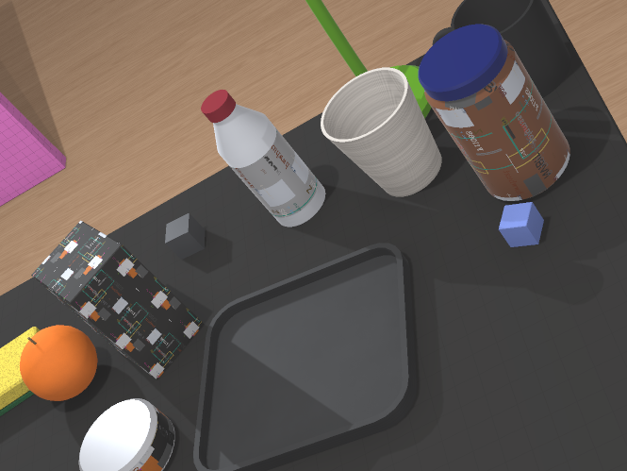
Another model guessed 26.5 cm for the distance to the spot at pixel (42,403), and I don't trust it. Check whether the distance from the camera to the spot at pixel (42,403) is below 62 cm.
no

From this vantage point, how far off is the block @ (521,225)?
93.3 cm

